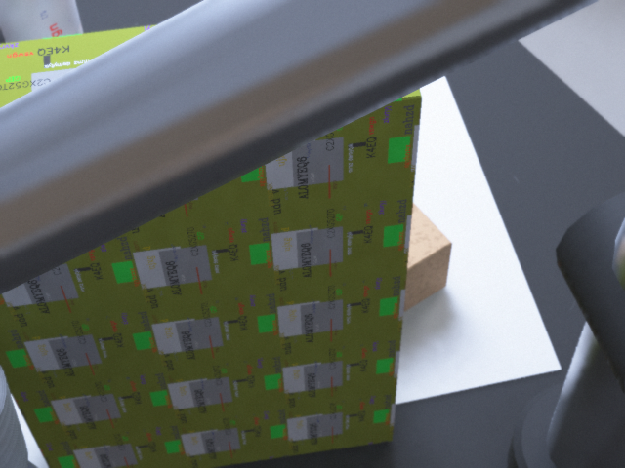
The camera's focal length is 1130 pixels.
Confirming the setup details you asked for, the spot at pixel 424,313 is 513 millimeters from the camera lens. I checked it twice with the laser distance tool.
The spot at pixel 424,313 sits 513 millimeters from the camera.
